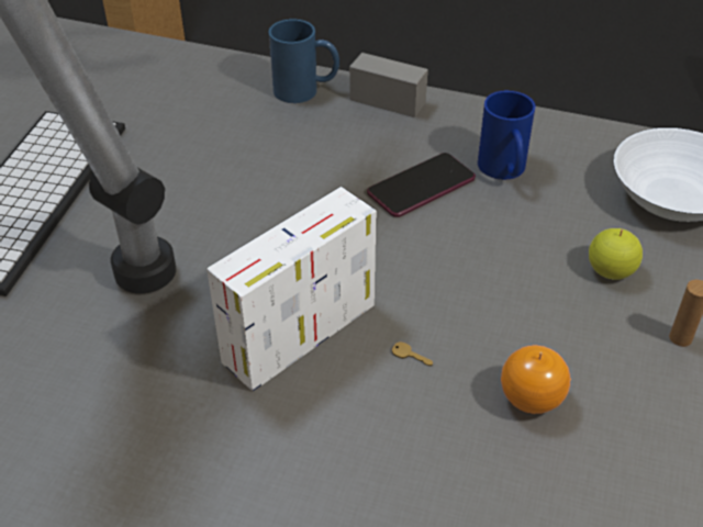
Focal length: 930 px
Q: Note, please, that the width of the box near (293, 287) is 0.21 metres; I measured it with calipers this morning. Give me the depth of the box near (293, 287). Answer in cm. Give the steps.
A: True span ≈ 21.0 cm (as stated)
Opposite edges: (217, 338), (375, 227)
Span in pixels = √((375 − 217)² + (338 − 227)²) = 193 px
Depth = focal length × true span / span in pixels = 930 × 21.0 / 193 = 101.2 cm
